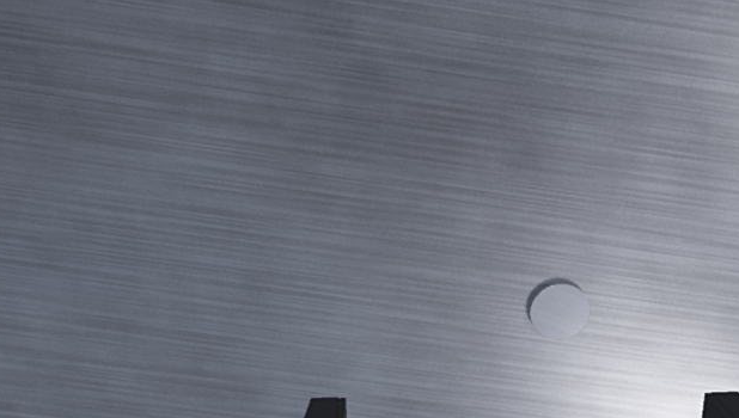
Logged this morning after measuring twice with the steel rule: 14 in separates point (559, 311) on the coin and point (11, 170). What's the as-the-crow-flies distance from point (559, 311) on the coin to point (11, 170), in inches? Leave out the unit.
14
